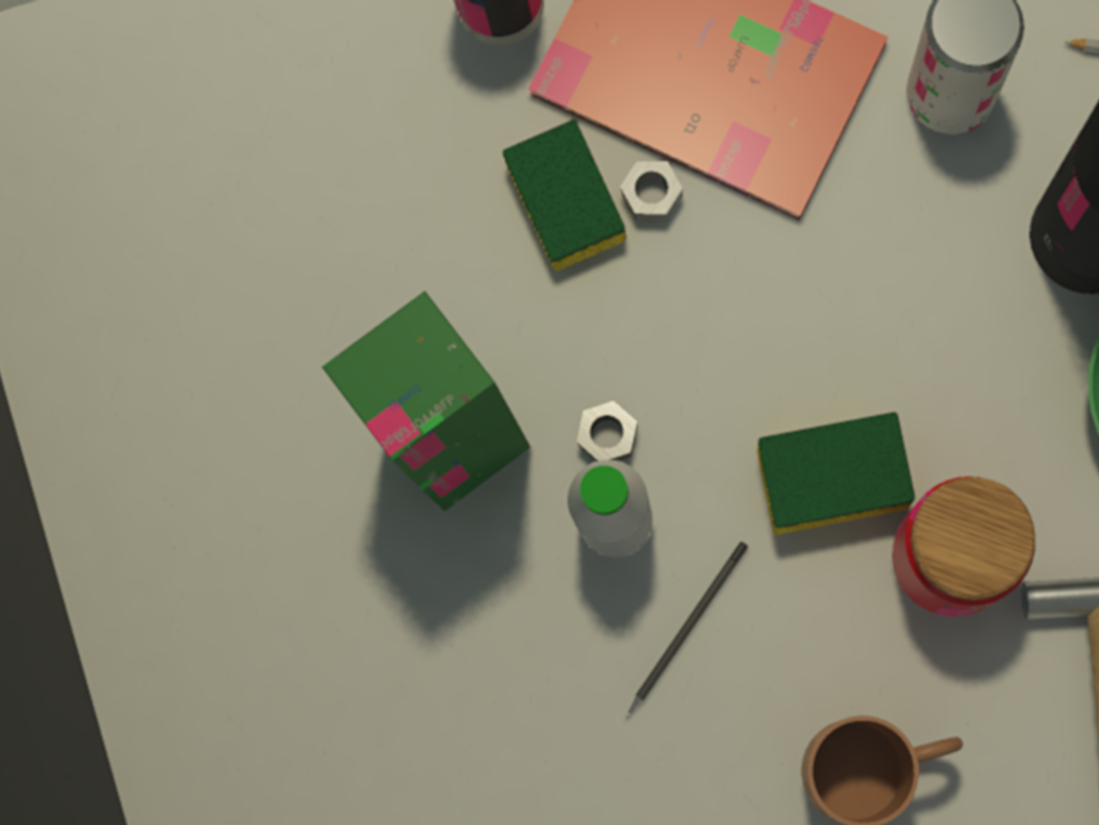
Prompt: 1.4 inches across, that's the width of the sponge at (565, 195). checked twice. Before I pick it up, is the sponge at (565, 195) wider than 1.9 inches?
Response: no

